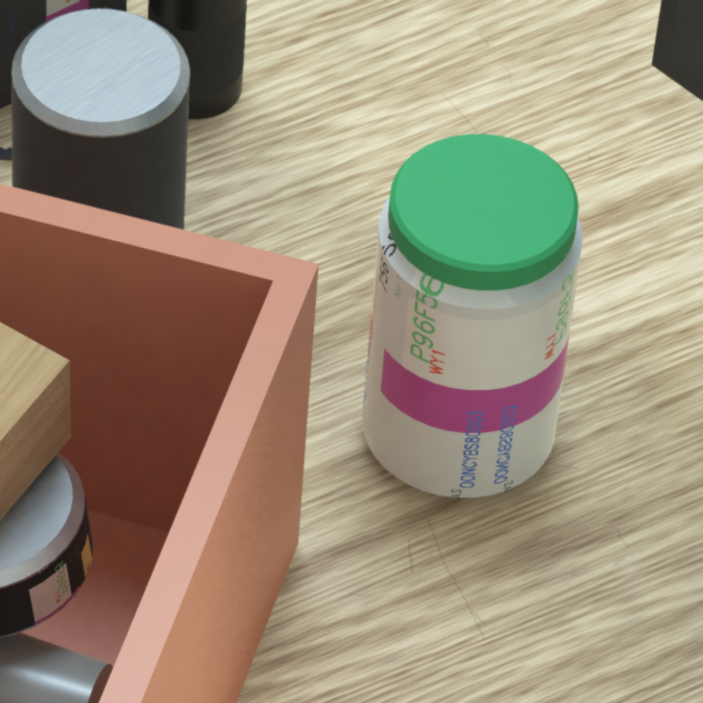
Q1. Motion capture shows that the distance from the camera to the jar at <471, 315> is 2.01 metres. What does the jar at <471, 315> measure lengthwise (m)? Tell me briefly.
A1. Along its longest axis, the jar at <471, 315> measures 0.19 metres.

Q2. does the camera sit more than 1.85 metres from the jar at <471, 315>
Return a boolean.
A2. true

